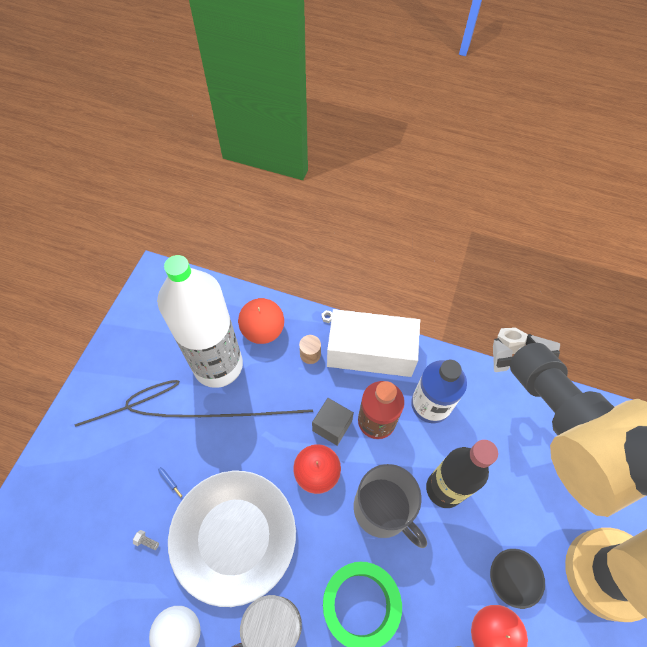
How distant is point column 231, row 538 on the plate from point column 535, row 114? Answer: Estimated: 215.8 centimetres.
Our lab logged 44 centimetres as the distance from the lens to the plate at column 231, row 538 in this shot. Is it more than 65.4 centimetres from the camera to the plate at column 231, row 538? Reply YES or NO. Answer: NO
